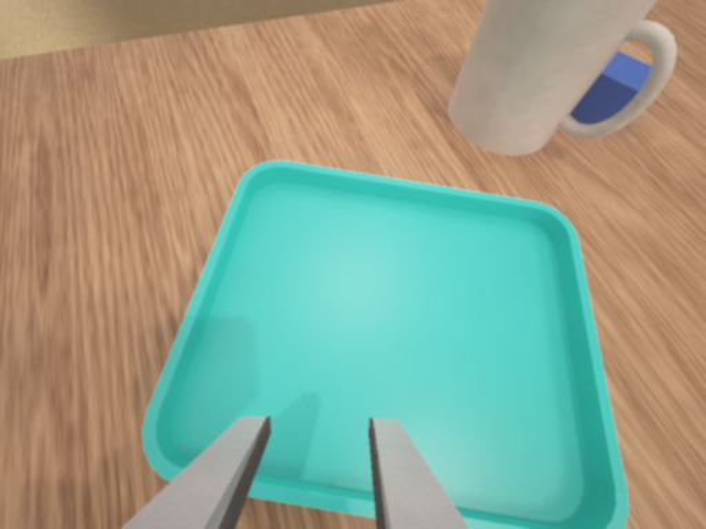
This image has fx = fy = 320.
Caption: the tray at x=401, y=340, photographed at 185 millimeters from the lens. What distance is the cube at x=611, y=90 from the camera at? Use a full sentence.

The distance from the camera to the cube at x=611, y=90 is 255 millimeters.

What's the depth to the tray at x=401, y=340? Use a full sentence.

Measured from the camera, the tray at x=401, y=340 is 185 millimeters away.

